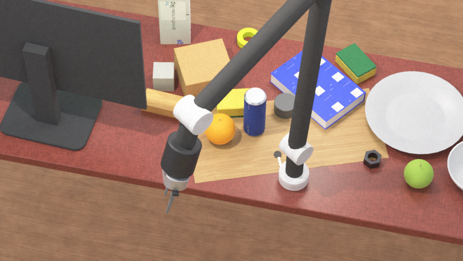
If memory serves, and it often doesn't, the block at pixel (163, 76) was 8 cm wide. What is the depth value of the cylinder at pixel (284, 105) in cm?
~306 cm
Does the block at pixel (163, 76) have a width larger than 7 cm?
no
